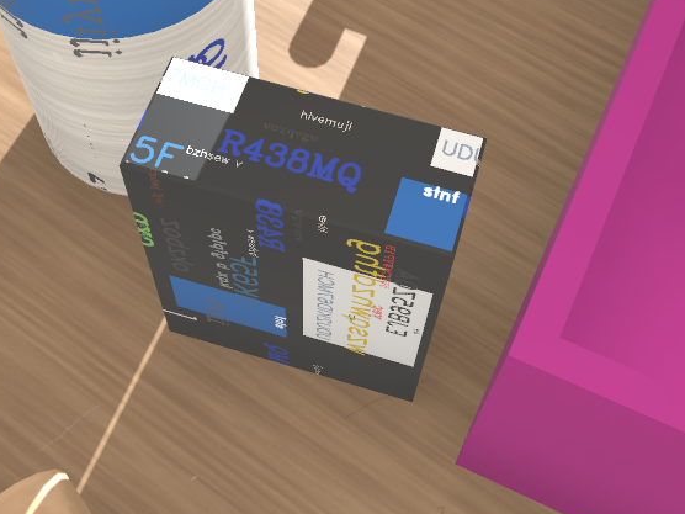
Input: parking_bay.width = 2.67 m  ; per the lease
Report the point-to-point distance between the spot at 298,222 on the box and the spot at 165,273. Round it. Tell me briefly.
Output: Estimated: 0.05 m.
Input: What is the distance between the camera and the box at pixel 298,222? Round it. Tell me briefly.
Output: Maybe 0.19 m.
